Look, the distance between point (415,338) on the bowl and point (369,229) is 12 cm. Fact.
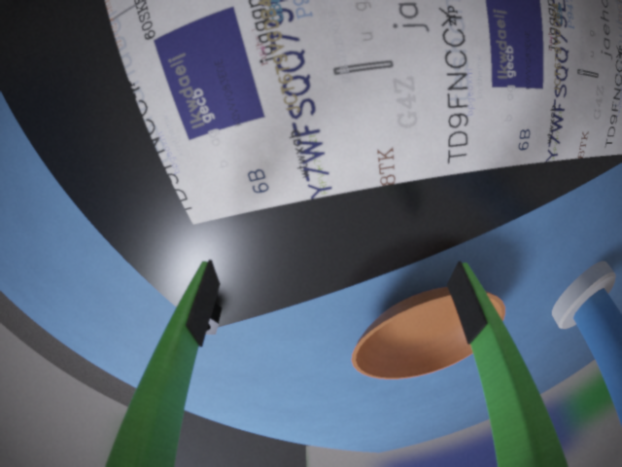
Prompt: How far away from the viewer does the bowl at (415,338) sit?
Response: The depth is 19.9 cm.

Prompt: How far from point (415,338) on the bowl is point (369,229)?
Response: Straight line: 12 cm.

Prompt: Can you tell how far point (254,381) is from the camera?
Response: The depth is 25.4 cm.

